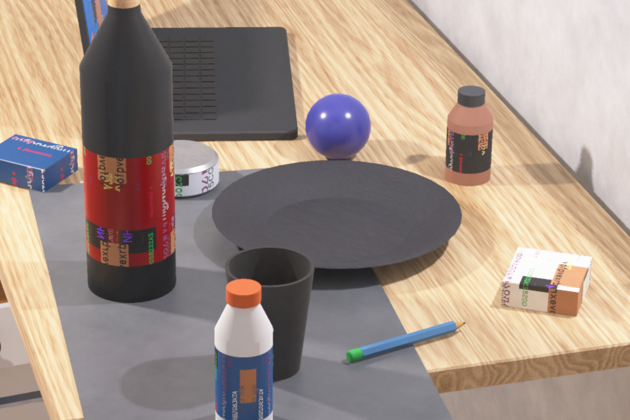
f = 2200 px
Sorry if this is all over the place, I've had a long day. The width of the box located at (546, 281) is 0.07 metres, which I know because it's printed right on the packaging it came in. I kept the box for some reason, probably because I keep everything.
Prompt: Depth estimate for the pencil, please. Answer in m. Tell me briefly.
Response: Depth: 1.8 metres.

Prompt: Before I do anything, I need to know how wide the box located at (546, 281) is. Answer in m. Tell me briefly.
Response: That's given as 0.07 metres.

